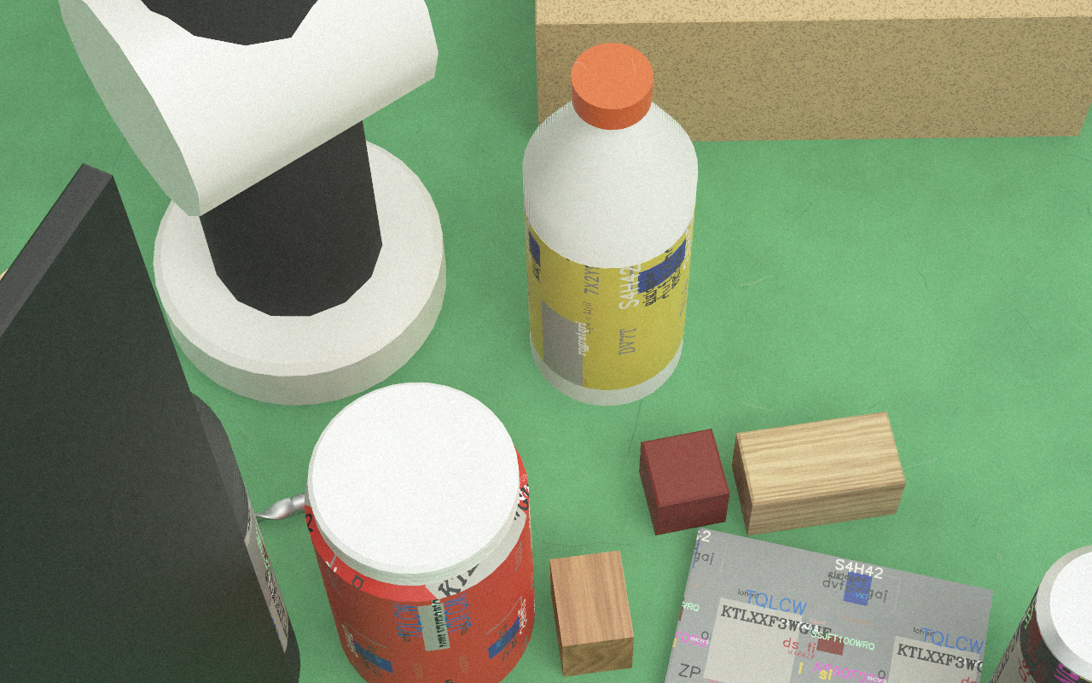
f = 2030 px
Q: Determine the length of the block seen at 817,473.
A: Around 2.7 in
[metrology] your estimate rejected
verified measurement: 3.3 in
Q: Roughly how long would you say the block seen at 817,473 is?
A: 3.3 in
